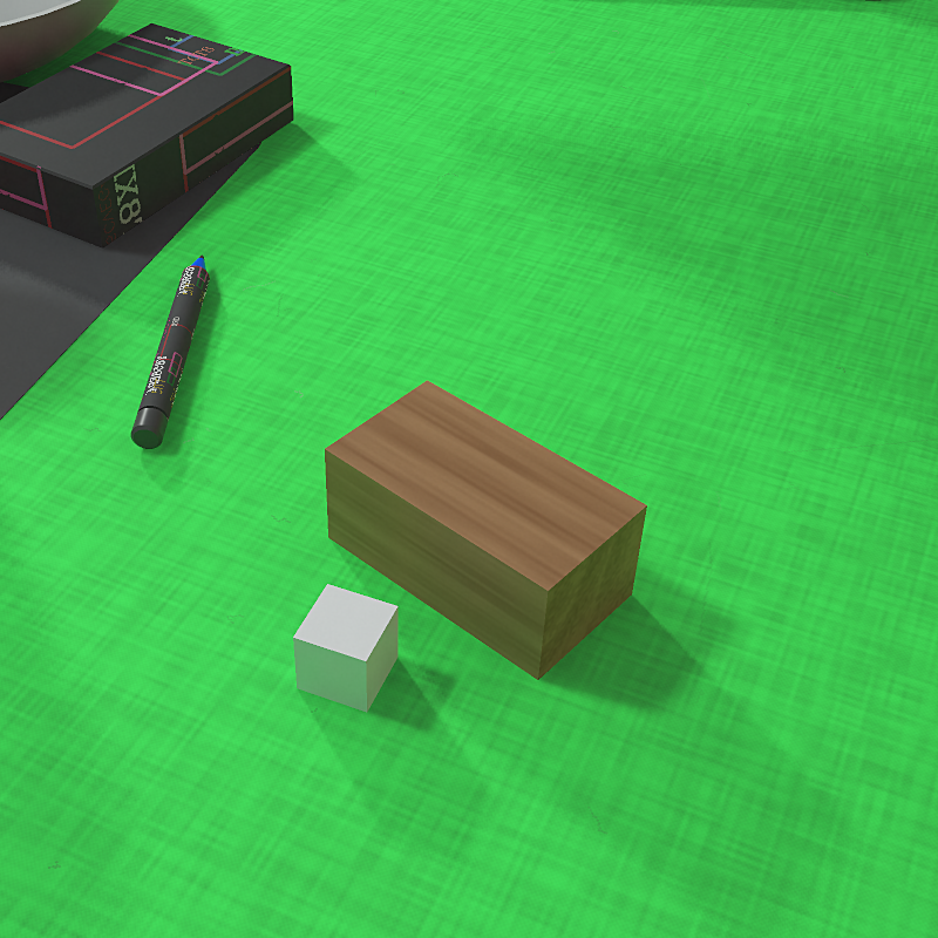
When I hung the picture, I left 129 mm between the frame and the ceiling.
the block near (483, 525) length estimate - 83 mm
